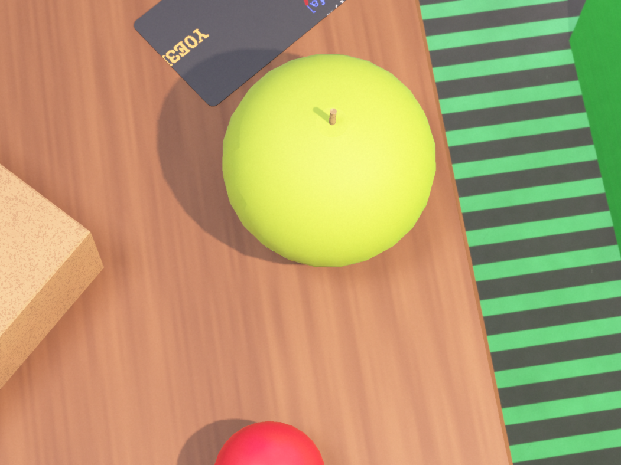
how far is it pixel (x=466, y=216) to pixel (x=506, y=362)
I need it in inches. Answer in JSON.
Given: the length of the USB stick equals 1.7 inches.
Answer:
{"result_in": 5.8}
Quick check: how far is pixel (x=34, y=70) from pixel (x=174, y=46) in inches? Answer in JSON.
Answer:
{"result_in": 2.4}
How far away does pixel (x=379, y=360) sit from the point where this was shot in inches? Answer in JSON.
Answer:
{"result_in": 23.1}
